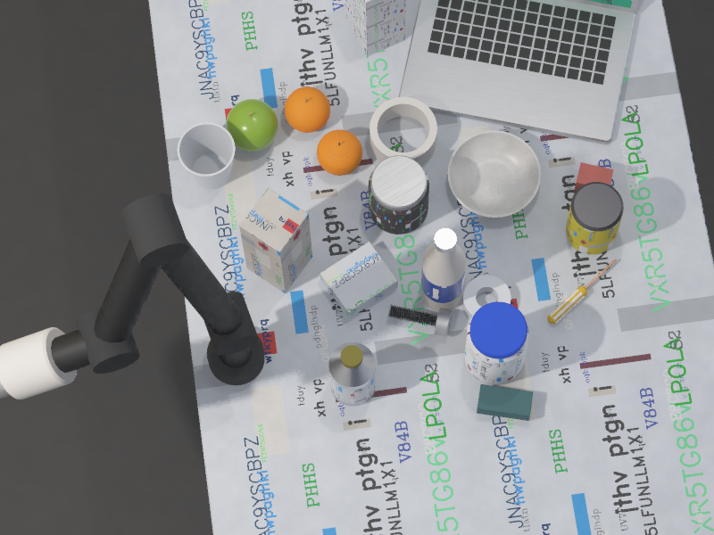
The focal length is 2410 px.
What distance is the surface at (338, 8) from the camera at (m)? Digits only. 3.6
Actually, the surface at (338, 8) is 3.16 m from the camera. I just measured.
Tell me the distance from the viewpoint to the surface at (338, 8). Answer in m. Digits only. 3.16
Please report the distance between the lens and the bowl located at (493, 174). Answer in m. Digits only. 3.08
